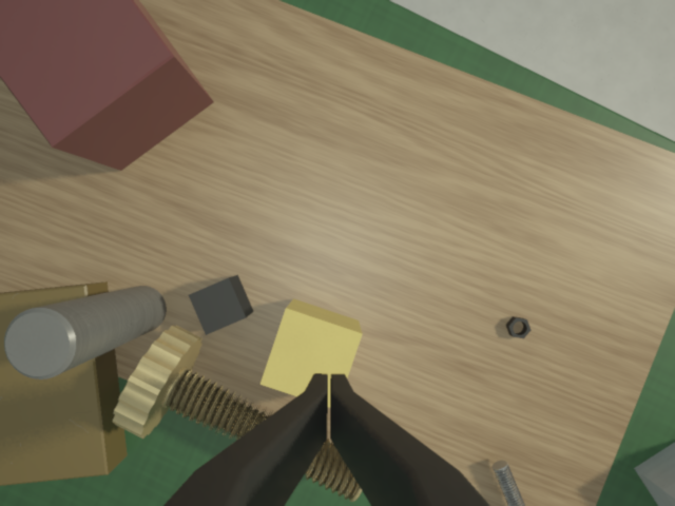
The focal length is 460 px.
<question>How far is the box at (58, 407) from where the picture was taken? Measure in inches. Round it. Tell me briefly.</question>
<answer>Looks like 8 inches.</answer>
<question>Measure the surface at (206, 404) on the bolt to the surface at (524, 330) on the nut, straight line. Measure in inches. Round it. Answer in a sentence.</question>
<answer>That's roughly 6 inches.</answer>
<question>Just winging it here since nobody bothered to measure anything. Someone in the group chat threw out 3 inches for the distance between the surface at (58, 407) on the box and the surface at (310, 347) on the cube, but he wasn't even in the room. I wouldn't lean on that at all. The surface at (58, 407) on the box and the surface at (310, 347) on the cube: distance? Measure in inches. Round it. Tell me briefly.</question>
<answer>Approximately 5 inches.</answer>
